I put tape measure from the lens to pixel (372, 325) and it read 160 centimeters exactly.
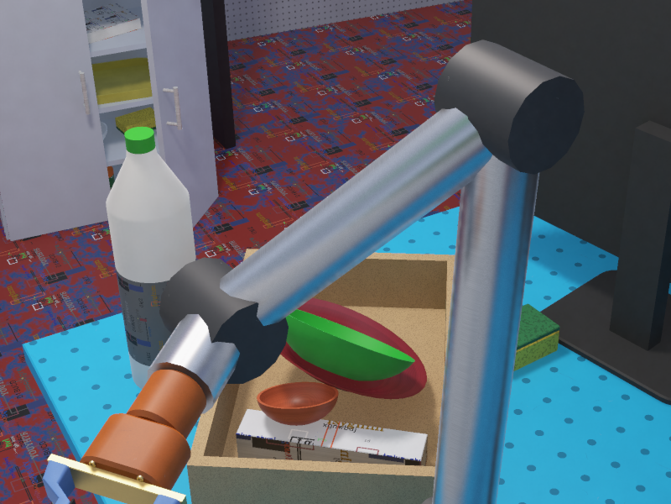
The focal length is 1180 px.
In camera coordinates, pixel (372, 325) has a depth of 160 centimeters.
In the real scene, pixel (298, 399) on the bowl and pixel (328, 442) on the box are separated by 8.2 centimeters, point to point.
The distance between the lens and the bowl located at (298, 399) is 146.4 centimeters.
